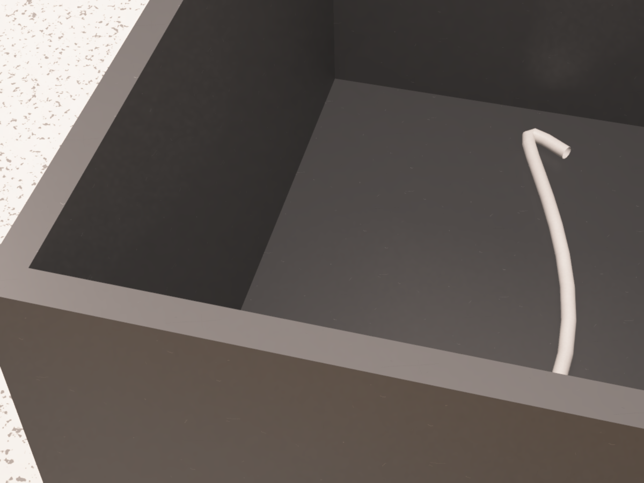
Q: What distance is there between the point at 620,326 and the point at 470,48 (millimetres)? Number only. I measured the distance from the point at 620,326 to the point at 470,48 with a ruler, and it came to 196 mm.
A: 196
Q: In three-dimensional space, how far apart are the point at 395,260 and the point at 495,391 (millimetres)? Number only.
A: 321
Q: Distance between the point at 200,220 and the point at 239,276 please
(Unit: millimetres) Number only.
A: 88
